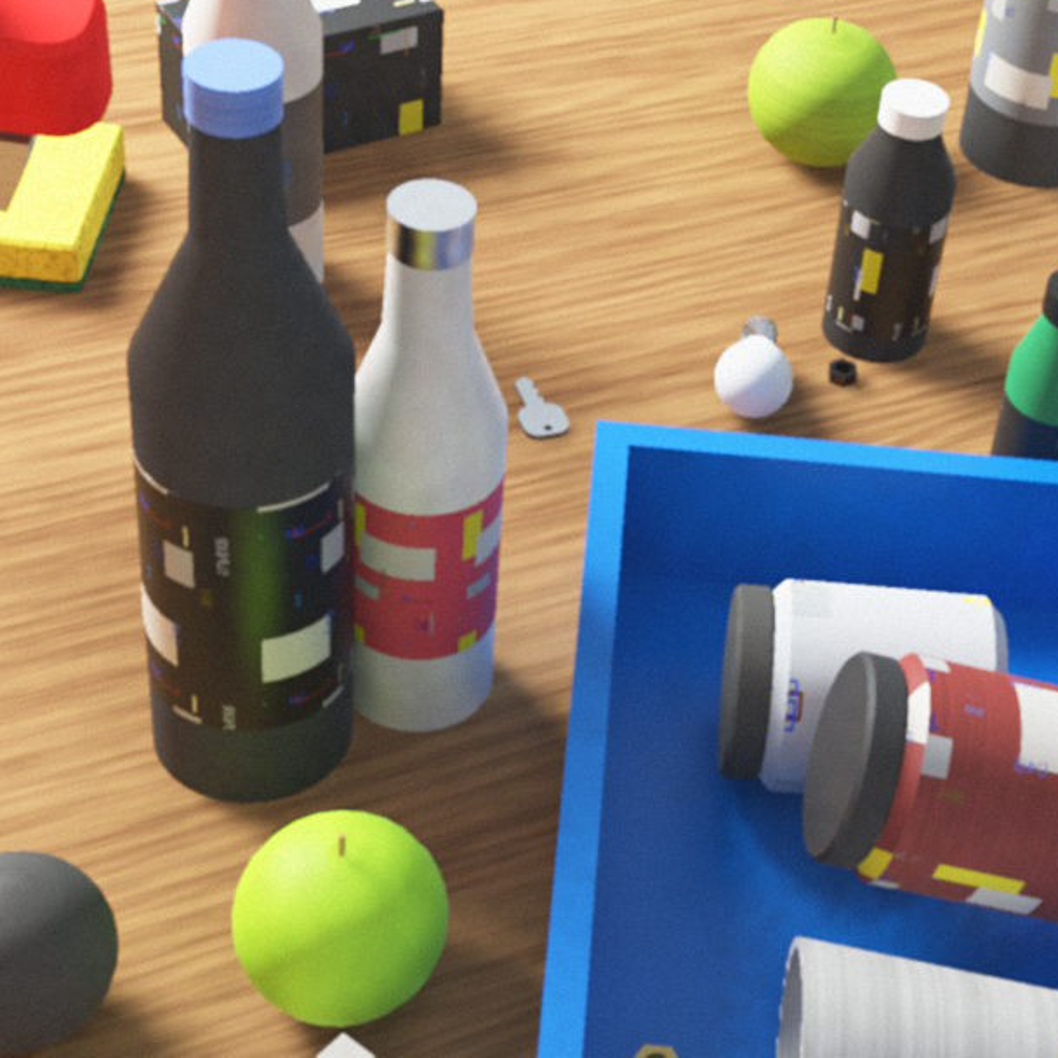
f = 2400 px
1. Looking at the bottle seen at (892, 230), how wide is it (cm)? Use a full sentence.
Measured across, the bottle seen at (892, 230) comes to 5 cm.
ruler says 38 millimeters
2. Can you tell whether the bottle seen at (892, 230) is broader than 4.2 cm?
no
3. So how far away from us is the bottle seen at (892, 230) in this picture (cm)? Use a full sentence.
The distance from the camera to the bottle seen at (892, 230) is 84.2 cm.
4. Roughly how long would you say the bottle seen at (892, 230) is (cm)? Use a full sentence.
The true length of the bottle seen at (892, 230), not its pixel size, is 10.6 cm.
